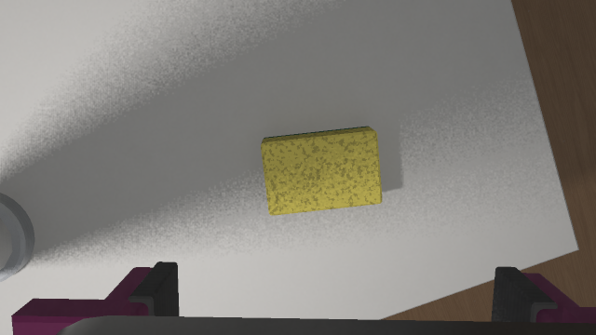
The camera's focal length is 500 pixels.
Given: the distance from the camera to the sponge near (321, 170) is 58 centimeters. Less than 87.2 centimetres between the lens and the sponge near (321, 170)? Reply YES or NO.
YES.
